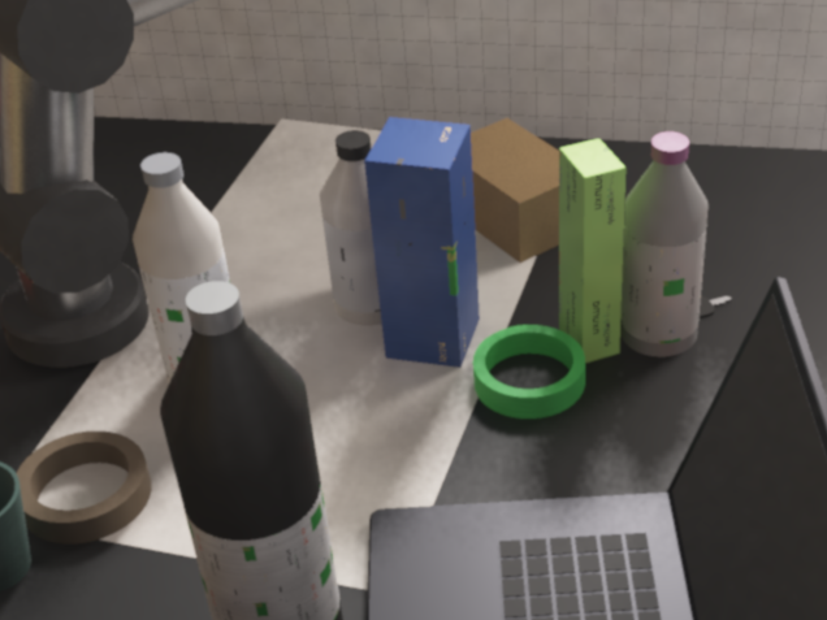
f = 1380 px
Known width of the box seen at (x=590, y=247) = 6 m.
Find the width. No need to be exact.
Roughly 6 centimetres. The 6 m figure must have the wrong number or unit.

